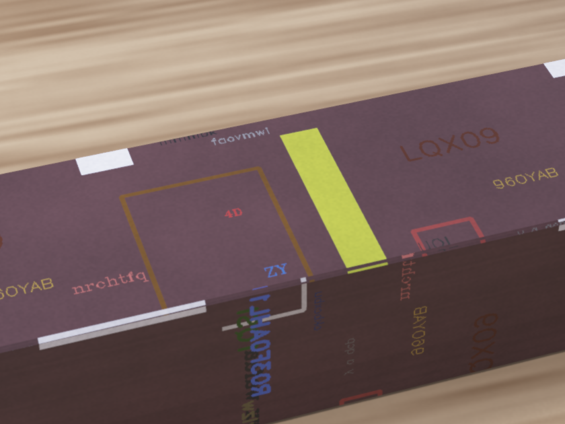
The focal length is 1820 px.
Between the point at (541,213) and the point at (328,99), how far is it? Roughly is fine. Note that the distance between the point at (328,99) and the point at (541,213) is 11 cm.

11 cm

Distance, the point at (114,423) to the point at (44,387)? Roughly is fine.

about 2 cm

